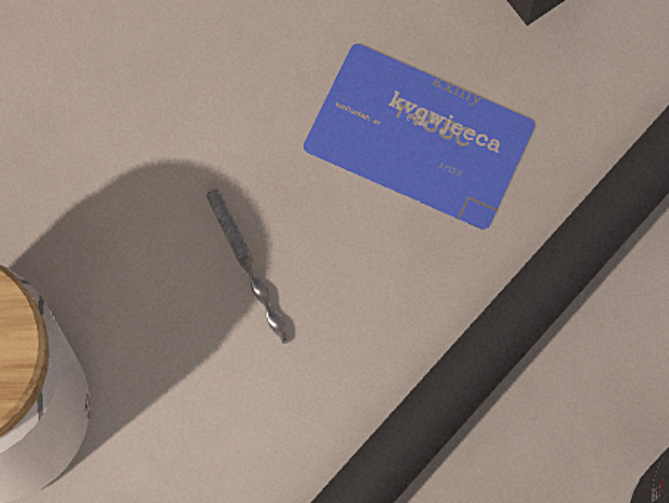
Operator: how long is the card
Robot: I'd put the card at 0.085 m.
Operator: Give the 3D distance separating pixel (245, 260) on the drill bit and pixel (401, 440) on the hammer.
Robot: roughly 0.104 m
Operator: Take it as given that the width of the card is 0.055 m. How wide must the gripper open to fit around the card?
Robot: No need to estimate: it's 0.055 m.
